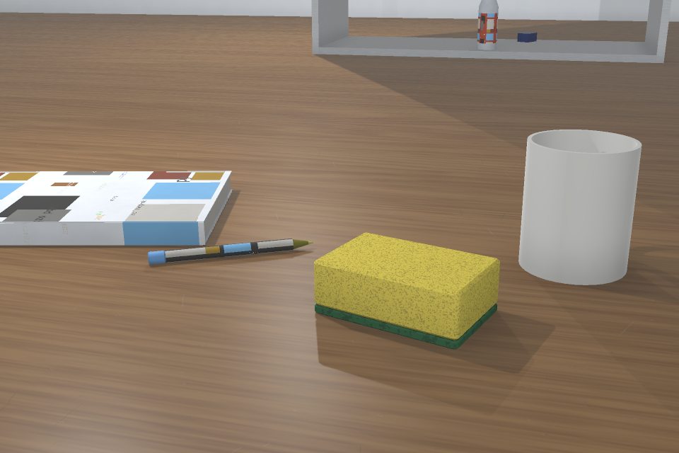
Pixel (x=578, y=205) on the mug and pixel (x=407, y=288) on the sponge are 0.162 metres apart.
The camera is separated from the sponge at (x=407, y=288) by 0.515 metres.
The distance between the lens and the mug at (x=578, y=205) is 0.589 metres.
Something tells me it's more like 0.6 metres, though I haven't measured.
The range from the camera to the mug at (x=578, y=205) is 0.589 metres.
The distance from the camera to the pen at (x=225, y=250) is 0.663 metres.
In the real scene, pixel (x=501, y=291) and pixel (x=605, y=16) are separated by 2.651 metres, point to point.
